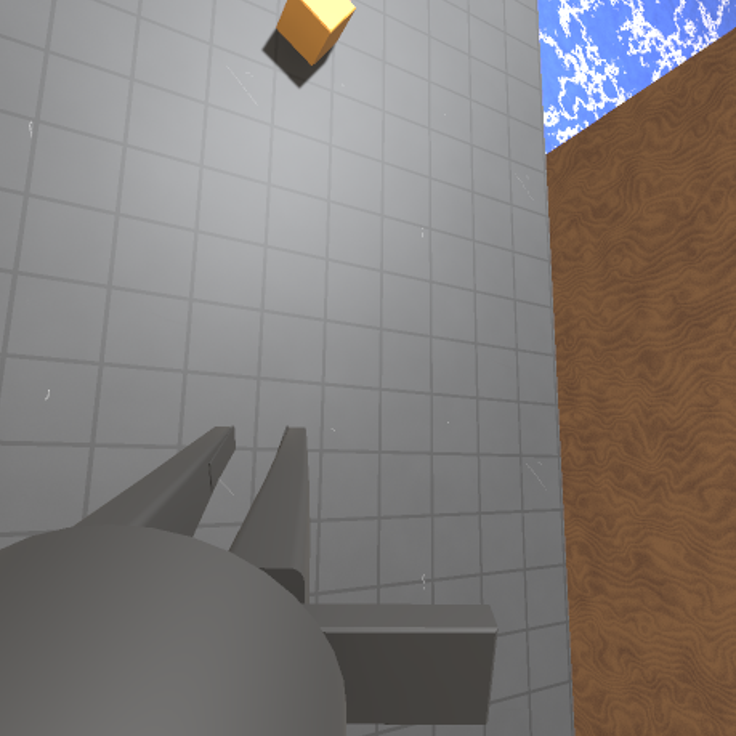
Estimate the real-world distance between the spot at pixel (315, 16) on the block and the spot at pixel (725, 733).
72.7 cm
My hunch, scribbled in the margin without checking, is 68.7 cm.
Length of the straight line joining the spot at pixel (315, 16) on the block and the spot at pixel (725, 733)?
72.7 cm
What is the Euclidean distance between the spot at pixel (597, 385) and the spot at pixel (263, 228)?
56.7 cm
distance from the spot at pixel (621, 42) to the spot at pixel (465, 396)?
264.3 cm
